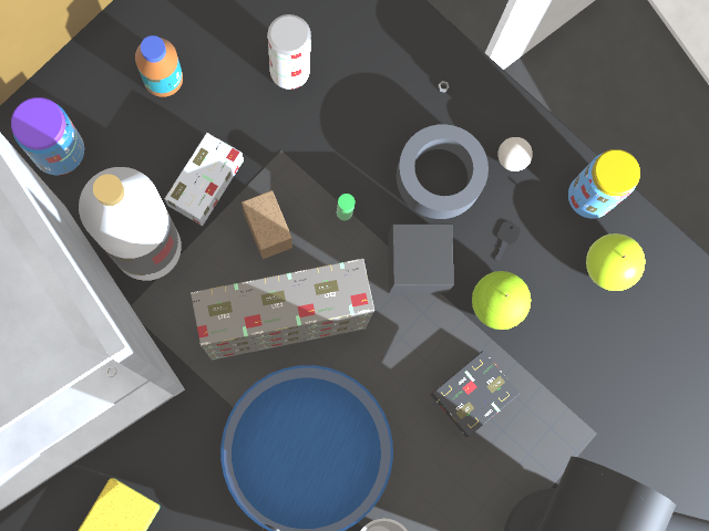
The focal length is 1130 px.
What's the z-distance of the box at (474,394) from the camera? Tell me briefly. It's about 1.42 metres away.
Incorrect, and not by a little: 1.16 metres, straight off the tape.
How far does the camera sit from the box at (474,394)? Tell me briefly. 1.16 metres from the camera.
